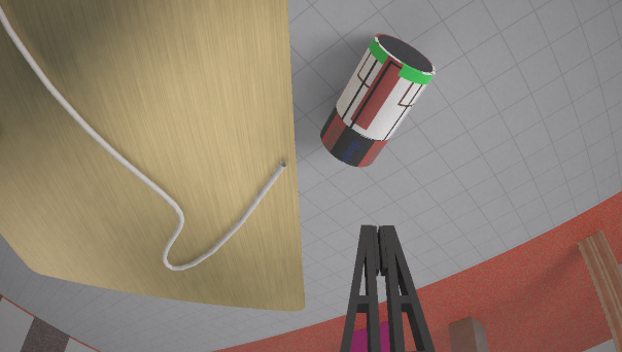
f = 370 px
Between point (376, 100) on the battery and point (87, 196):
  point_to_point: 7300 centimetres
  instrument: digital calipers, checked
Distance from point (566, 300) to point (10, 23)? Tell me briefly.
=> Around 292.9 centimetres, point to point.
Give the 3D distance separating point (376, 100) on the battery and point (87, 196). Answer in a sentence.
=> It looks closer to 24.9 centimetres, so I'd double-check that 7300 centimetres.
